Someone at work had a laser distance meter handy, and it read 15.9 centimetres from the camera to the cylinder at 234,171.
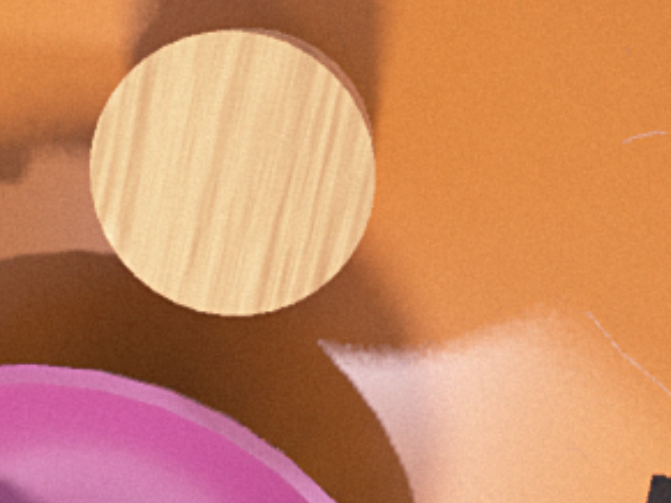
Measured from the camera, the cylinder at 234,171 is 15.9 centimetres away.
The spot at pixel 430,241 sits 18.7 centimetres from the camera.
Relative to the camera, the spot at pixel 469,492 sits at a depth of 19.9 centimetres.
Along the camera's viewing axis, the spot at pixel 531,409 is 19.4 centimetres out.
